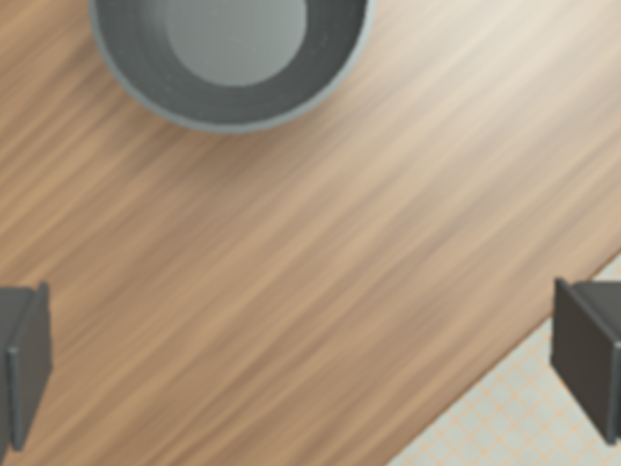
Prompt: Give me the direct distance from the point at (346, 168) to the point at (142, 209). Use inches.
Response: ~3.3 in.

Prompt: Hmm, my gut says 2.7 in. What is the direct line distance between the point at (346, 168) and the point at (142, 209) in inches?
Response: ~3.3 in.

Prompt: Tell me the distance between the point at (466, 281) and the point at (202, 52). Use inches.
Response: ~5.5 in.

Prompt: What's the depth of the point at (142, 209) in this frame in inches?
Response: ~17.4 in.

